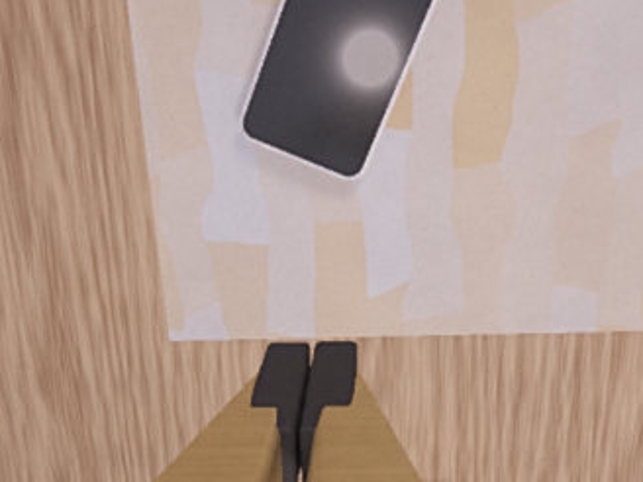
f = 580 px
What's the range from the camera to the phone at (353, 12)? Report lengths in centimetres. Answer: About 26.9cm
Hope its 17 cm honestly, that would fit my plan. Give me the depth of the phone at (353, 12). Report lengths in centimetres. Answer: About 26.9cm
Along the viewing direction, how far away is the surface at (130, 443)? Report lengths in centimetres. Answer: About 36cm
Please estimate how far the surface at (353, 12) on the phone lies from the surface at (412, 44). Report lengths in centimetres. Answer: About 3.1cm
